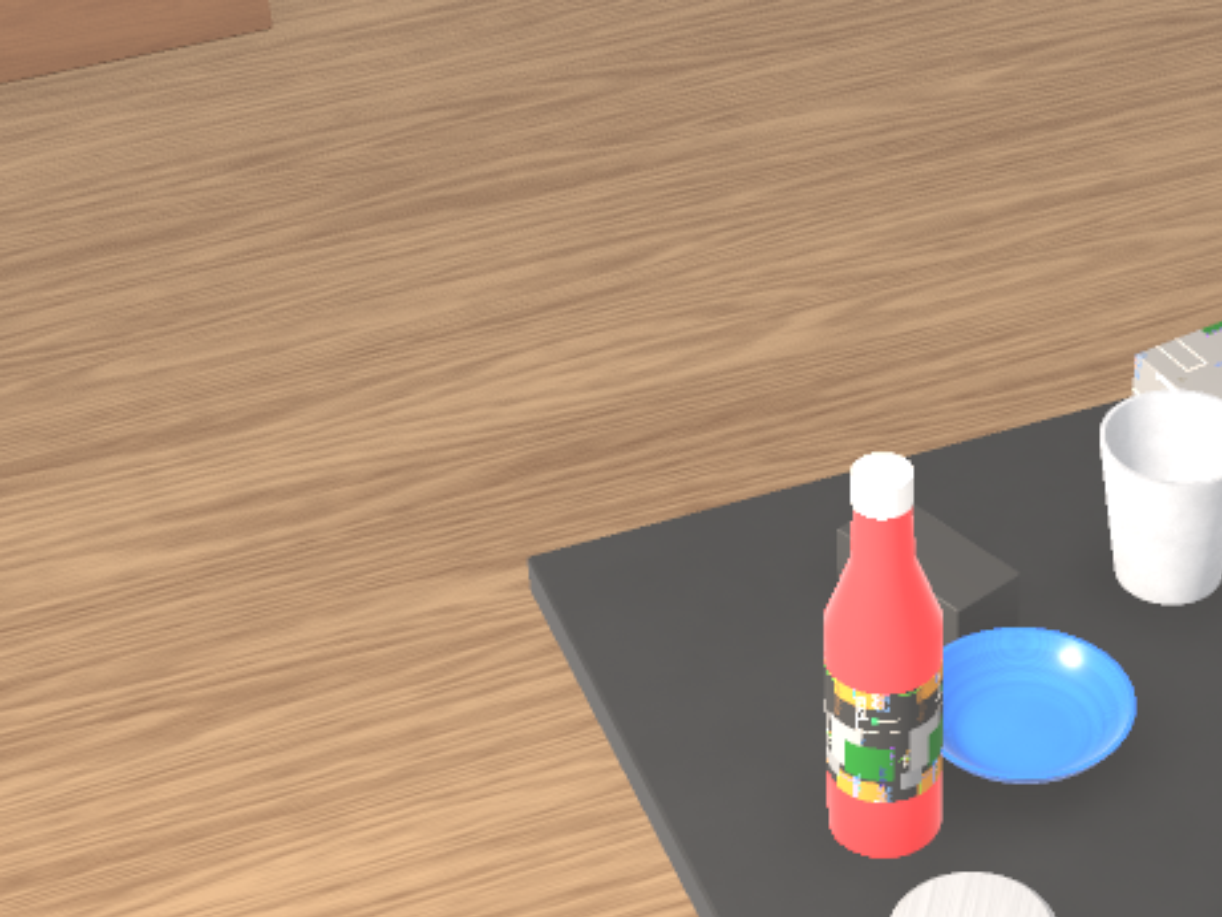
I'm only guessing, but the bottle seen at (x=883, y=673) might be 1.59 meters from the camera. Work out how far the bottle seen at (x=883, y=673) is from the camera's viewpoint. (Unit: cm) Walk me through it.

True span ≈ 5.8 cm
Endpoints: (824, 655), (941, 655)
Span in pixels = 941 − 824 = 117 px
Focal length ≈ 2790 px
Distance = focal length × true span / span in pixels = 2790 × 5.8 / 117 = 138.3 cm
